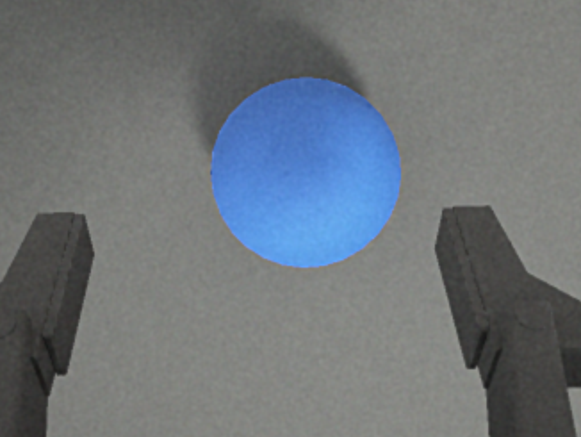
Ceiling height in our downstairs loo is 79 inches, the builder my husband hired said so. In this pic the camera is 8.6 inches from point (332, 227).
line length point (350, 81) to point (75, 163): 4.6 inches
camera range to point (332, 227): 8.6 inches
